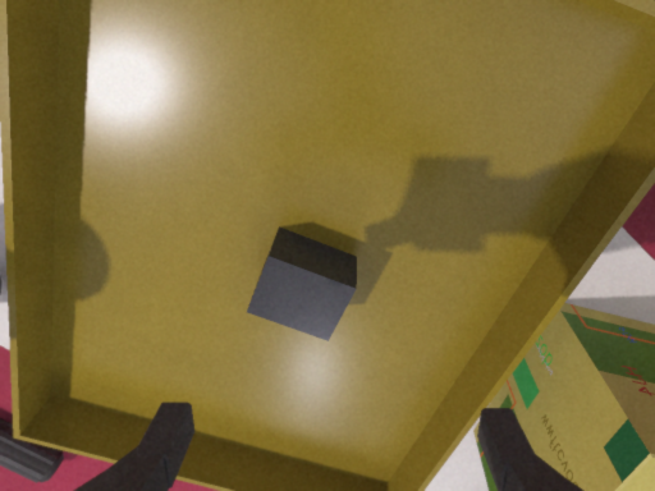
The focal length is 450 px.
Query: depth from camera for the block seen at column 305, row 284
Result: About 19.7 centimetres
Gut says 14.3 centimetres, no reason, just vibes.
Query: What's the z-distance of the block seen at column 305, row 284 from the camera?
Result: About 19.7 centimetres
